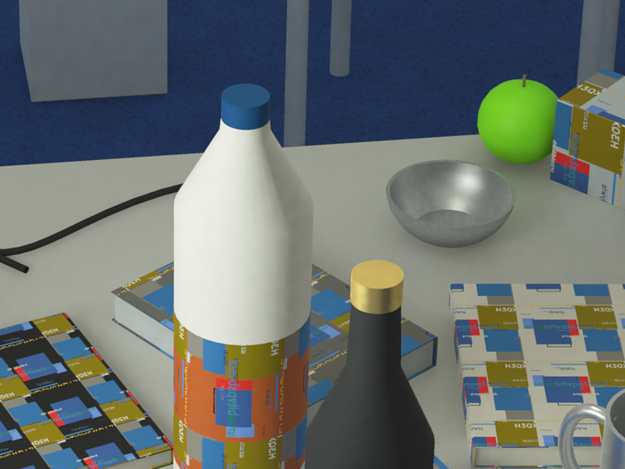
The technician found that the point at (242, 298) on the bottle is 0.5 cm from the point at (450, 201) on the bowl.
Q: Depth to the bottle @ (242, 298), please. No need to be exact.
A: 1.9 m
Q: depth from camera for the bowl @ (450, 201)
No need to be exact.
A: 2.4 m
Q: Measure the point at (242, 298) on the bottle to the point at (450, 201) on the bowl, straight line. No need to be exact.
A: That 0.5 cm doesn't fit this picture. I'd estimate 0.5 m.
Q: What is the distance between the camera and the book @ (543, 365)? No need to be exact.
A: 2.1 m
